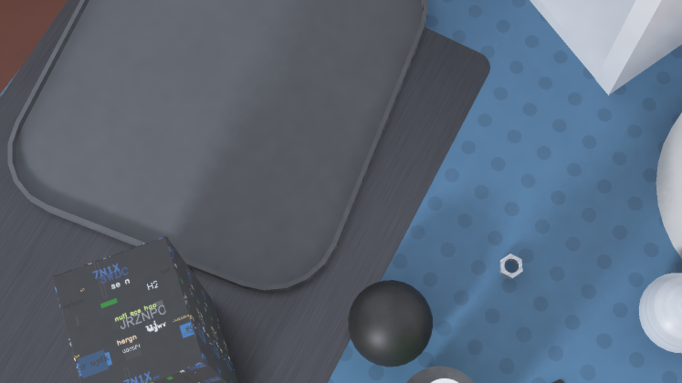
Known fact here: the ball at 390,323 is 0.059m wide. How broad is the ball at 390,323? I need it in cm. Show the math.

Physical span ~ 5.9 cm, as given
So the width is 5.9 cm.
